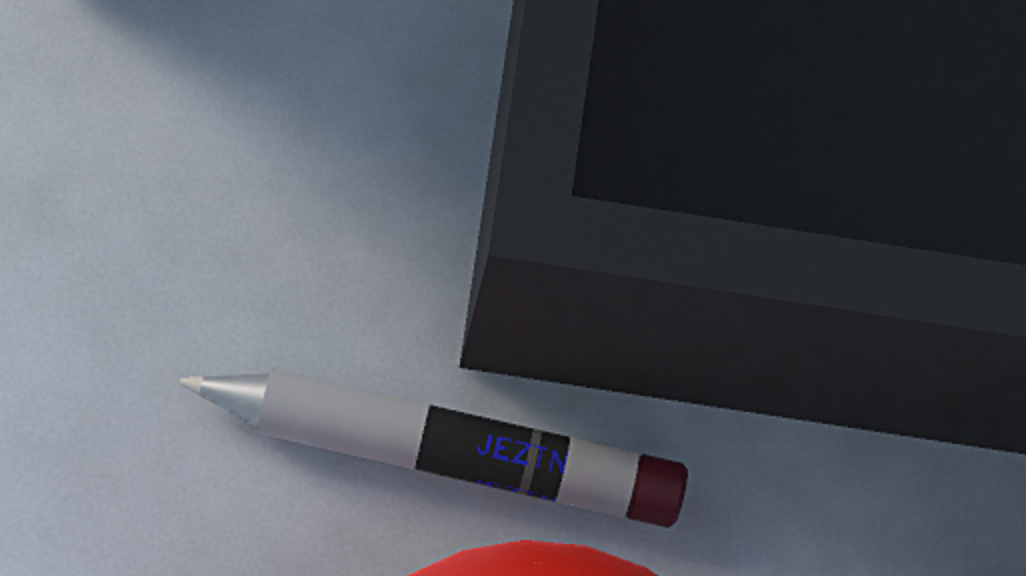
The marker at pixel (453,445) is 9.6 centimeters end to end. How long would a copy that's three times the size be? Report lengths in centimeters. That would be 28.8 centimeters.
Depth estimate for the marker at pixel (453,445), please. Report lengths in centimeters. The camera is 42 centimeters from the marker at pixel (453,445).
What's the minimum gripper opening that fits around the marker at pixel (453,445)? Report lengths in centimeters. 1.2 centimeters
